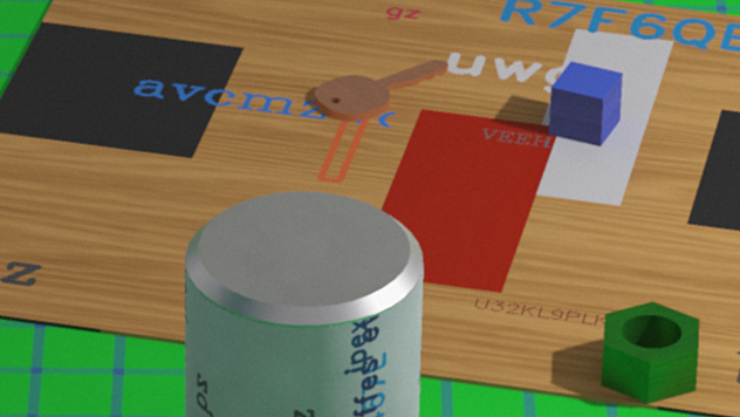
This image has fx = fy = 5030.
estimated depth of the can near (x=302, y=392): 1.55 metres.
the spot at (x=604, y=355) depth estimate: 1.69 metres.
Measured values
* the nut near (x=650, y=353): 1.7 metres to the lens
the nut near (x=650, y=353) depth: 1.7 metres.
